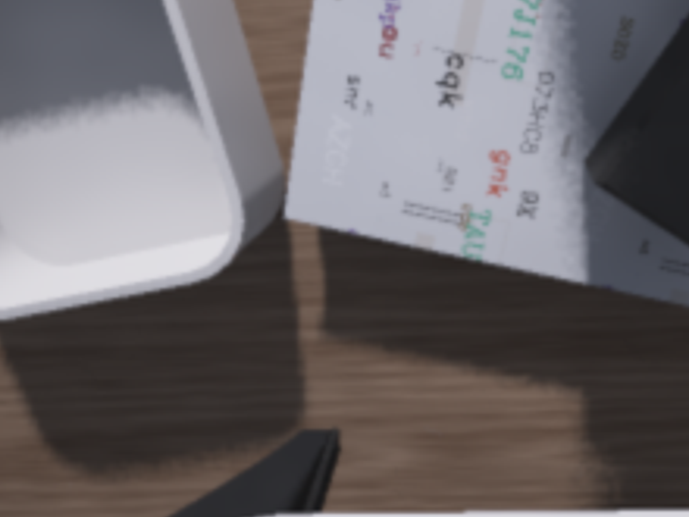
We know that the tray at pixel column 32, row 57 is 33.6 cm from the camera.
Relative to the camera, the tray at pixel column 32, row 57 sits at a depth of 33.6 cm.
